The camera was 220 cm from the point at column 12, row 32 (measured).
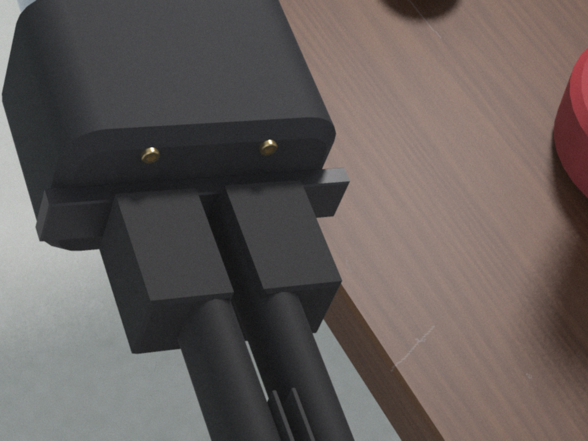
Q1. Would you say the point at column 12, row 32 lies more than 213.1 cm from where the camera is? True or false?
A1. true

